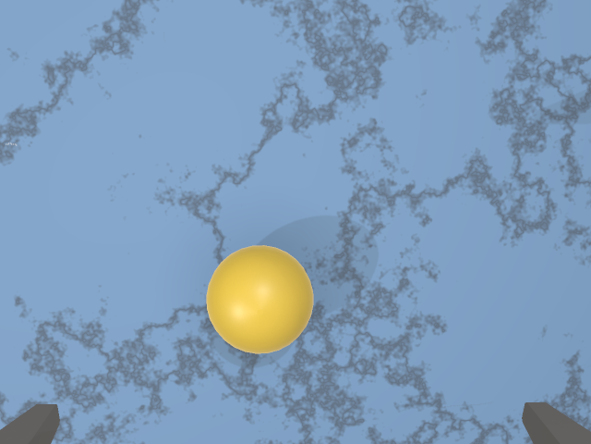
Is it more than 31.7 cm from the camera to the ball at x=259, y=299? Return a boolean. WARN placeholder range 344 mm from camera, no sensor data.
False
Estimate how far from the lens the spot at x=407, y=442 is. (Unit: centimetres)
About 33 cm.
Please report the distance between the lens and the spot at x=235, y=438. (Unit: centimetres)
About 32.3 cm.
